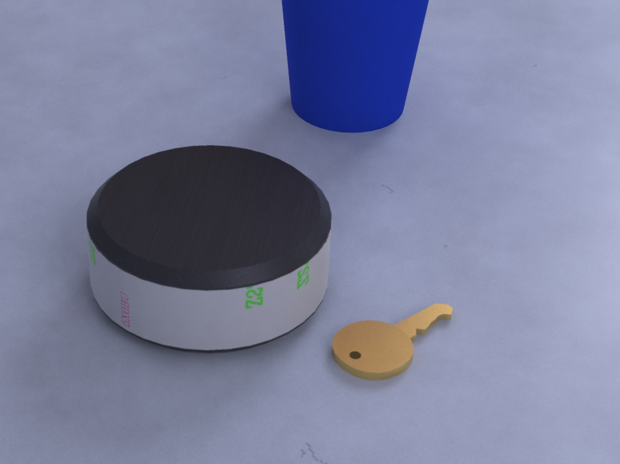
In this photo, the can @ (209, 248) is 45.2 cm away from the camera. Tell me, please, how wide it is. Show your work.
Depth ≈ 45.2 cm (as stated)
Opposite edges: (88, 249), (329, 249)
Size in the image = 329 - 88 = 241 px
Focal length ≈ 1330 px
Actual size = depth * size in the image / focal length = 45.2 * 241 / 1330 = 8.2 cm
